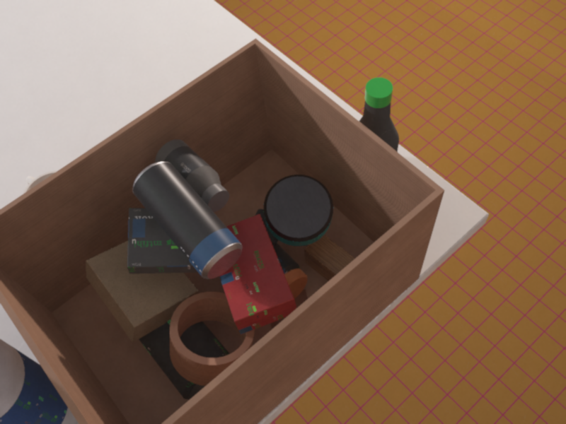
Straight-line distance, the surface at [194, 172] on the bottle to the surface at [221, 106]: 4.9 in.
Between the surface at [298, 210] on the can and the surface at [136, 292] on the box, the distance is 8.3 in.
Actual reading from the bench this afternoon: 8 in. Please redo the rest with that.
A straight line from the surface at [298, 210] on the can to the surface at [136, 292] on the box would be 8 in long.
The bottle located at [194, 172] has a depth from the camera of 25.7 in.
